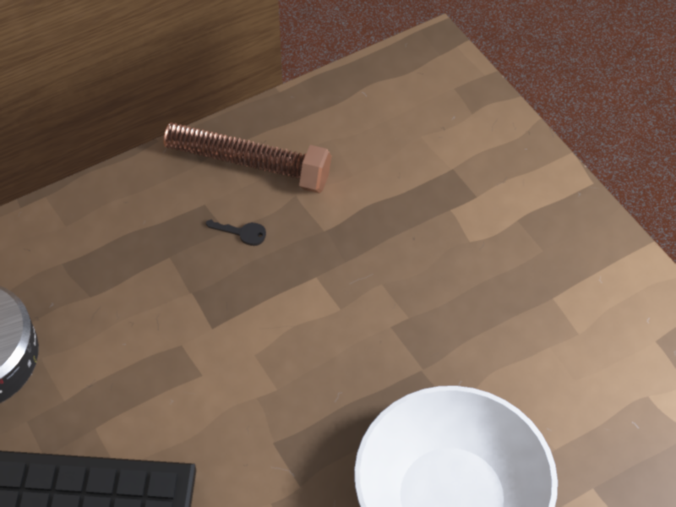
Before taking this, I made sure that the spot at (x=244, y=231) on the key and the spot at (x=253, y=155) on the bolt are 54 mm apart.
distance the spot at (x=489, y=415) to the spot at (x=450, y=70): 290 mm
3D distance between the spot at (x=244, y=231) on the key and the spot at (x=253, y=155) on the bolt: 54 mm
